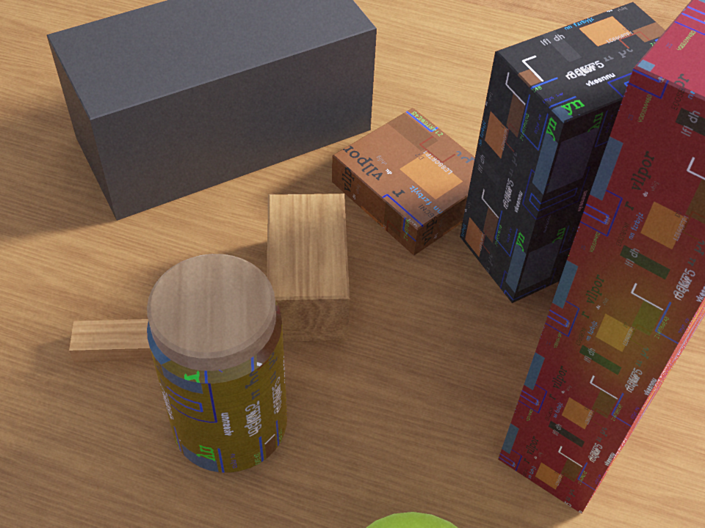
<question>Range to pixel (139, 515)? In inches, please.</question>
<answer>20 in</answer>
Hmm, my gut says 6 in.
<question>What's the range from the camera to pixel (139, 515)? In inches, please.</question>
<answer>20 in</answer>
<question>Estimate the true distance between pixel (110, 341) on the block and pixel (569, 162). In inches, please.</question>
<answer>11 in</answer>
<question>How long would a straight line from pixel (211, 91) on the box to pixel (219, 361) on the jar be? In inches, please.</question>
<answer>9 in</answer>
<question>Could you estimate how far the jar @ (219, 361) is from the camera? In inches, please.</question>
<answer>17 in</answer>
